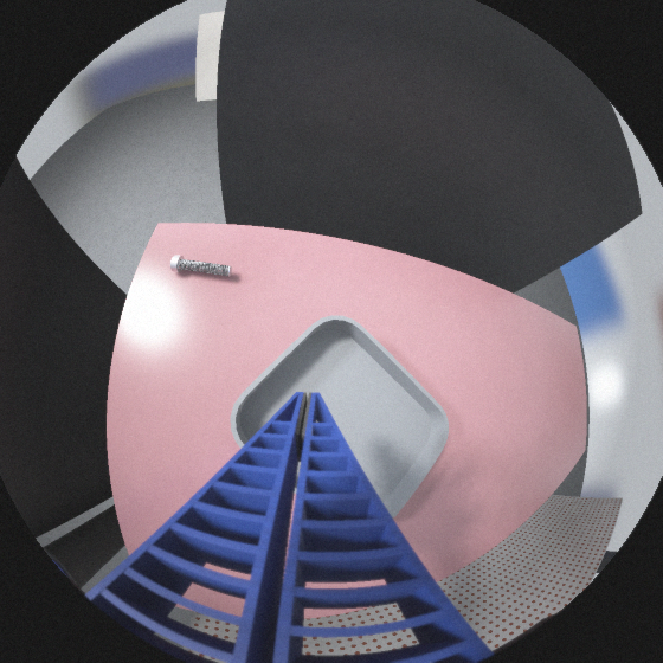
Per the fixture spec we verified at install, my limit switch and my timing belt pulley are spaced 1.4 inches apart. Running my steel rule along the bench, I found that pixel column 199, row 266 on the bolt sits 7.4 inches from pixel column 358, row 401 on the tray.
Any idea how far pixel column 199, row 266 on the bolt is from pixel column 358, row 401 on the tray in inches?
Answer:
7.4 inches
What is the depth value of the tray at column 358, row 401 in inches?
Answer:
7.4 inches
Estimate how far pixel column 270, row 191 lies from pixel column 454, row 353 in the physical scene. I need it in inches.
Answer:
18.5 inches
